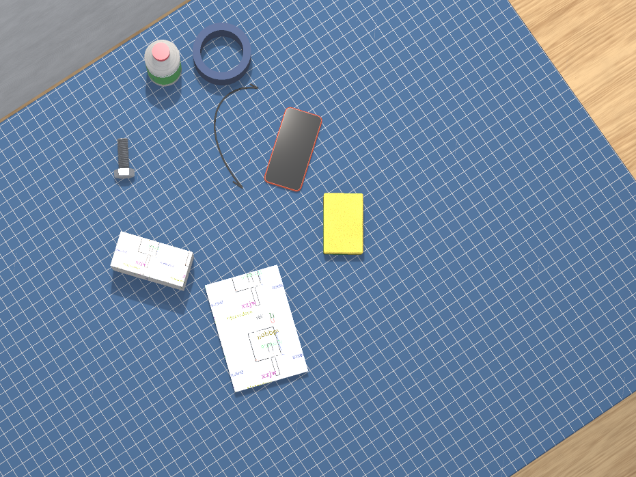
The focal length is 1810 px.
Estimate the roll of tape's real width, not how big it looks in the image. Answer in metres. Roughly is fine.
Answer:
0.1 m
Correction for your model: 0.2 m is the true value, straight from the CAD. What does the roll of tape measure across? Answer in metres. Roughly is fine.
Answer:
0.2 m
